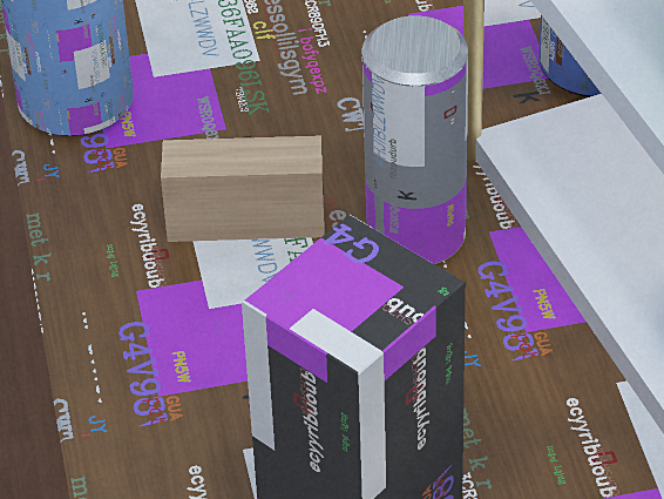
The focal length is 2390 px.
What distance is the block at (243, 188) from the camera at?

The depth is 1255 mm.

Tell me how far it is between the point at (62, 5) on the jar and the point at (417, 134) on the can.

Straight line: 215 mm.

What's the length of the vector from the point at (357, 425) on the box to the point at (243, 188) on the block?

Straight line: 298 mm.

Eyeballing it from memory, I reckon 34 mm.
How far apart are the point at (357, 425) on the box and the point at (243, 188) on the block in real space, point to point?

Roughly 298 mm.

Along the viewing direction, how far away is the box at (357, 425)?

The box at (357, 425) sits about 982 mm away.

